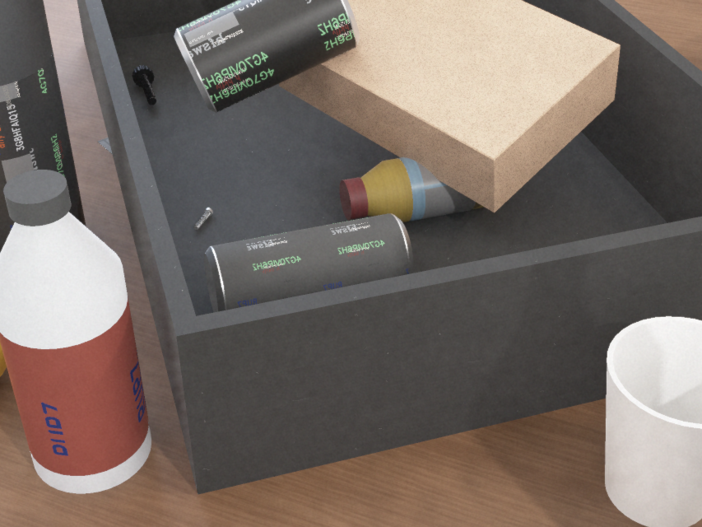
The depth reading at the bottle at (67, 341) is 52.7 cm.
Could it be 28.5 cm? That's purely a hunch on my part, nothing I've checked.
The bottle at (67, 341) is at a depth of 52.7 cm.
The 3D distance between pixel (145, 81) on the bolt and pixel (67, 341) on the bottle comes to 46.8 cm.
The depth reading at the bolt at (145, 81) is 94.6 cm.
